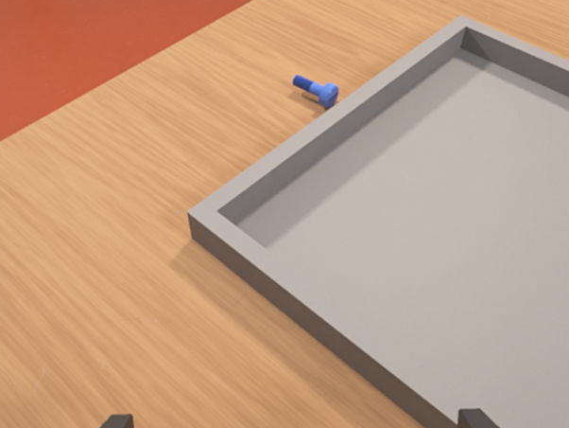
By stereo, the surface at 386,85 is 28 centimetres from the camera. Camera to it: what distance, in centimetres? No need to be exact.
28
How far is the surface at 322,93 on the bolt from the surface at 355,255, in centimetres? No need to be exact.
9
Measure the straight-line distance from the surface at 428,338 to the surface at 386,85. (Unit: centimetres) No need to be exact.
13
